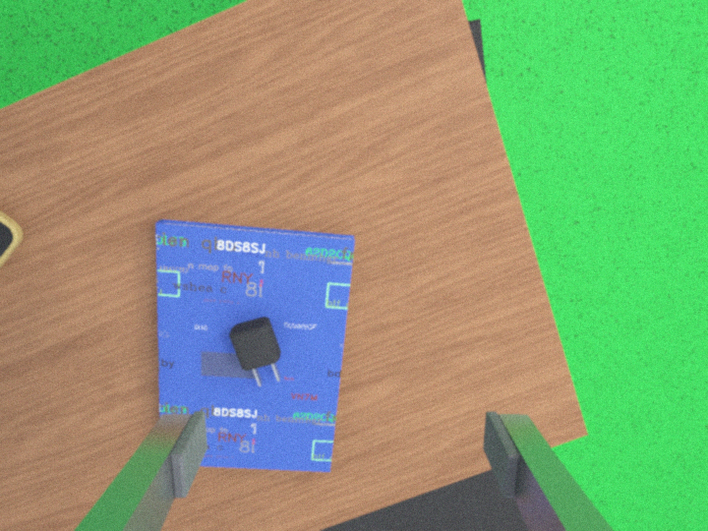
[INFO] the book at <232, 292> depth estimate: 32.7 centimeters
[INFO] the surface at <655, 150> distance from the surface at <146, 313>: 101 centimeters
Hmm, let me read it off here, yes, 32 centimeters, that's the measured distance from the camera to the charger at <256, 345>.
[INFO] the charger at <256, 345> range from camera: 32 centimeters
